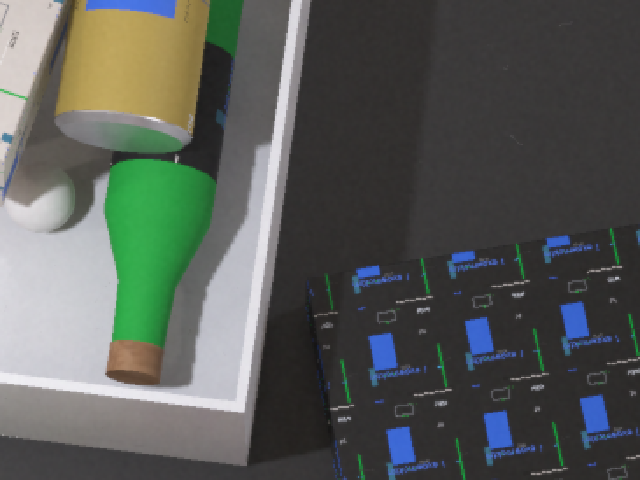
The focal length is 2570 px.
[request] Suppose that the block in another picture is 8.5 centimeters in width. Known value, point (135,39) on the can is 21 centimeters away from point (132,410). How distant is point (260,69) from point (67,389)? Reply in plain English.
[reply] Straight line: 29 centimeters.
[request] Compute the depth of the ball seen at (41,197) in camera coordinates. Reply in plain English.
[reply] 153 centimeters from the camera.
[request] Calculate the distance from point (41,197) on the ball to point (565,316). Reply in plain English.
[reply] Straight line: 32 centimeters.
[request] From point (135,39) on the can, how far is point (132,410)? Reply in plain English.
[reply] I get 21 centimeters.
